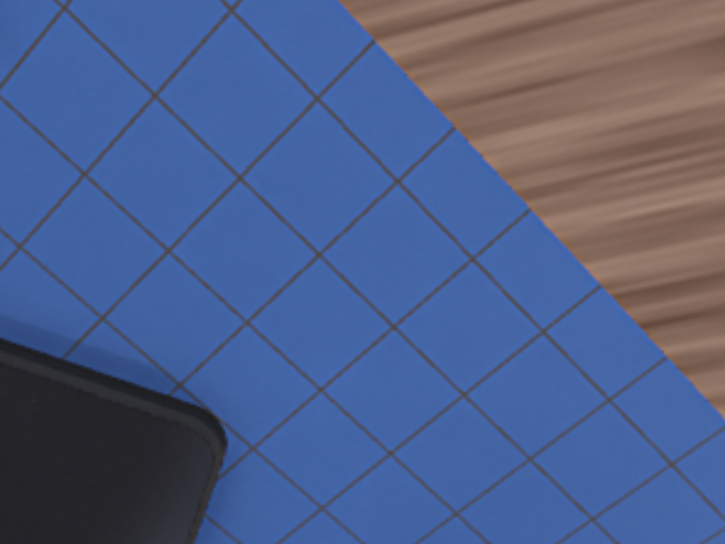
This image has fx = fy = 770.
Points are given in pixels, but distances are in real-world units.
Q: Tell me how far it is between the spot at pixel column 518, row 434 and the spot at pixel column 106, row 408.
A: 95 mm
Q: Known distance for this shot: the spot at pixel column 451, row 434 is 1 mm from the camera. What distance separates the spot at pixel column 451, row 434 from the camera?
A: That 1 mm doesn't fit this picture. I'd estimate 182 mm.
